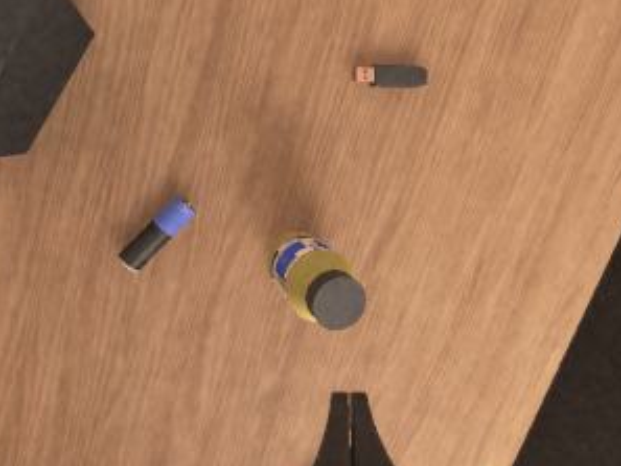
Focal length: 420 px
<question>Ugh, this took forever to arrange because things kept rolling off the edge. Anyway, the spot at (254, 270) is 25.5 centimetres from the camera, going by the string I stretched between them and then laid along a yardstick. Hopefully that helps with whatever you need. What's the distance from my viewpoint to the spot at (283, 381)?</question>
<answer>27.5 centimetres</answer>
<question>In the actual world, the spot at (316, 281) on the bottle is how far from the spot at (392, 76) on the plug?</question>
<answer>12.9 centimetres</answer>
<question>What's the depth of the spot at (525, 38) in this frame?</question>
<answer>27.8 centimetres</answer>
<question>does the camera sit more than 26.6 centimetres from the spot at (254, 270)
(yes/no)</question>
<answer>no</answer>
